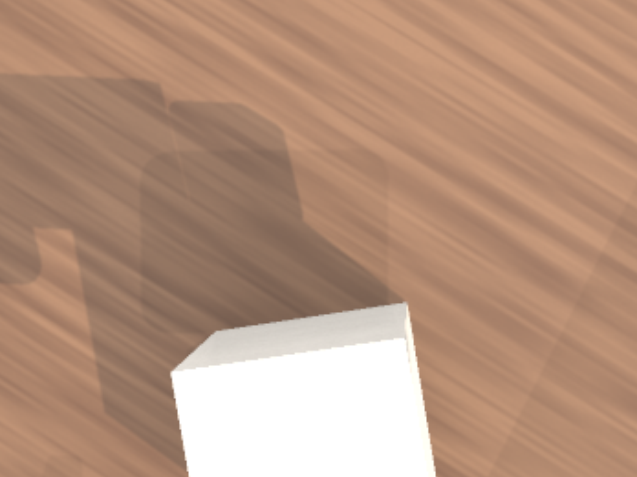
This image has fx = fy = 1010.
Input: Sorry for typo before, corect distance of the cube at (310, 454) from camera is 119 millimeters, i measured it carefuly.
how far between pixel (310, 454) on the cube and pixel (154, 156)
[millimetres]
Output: 52 millimeters.
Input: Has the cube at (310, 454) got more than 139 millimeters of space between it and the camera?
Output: No.
